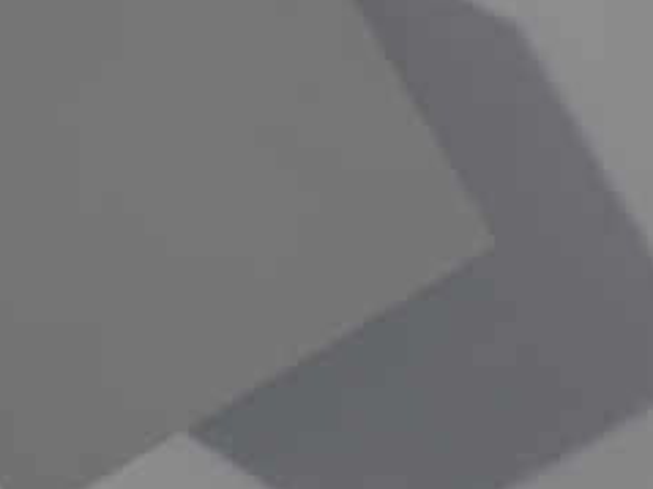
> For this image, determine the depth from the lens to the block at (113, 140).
8.6 cm
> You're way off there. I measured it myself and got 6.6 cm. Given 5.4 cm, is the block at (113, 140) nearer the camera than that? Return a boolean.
false
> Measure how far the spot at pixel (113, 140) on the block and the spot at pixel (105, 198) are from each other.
0.3 cm
